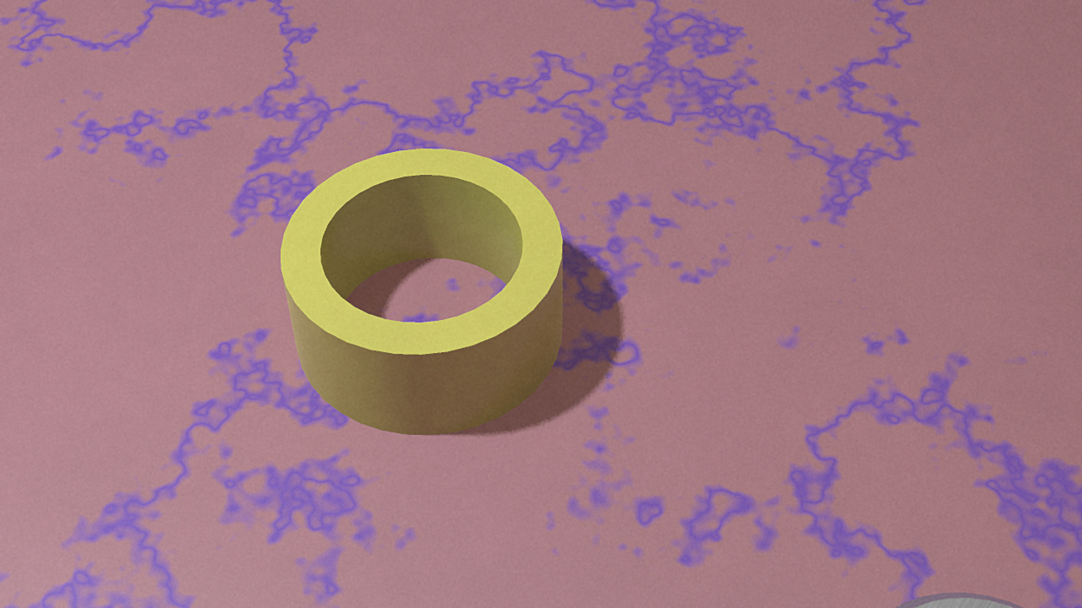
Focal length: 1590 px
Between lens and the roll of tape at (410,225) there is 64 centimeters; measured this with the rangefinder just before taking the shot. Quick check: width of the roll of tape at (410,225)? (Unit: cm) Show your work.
Depth: about 64.0 cm, as given
Edges: (286, 291), (561, 291)
Size in pixels = 561 - 286 = 275 px
Physical size = depth * size in pixels / focal length = 64.0 * 275 / 1590 = 11.1 cm
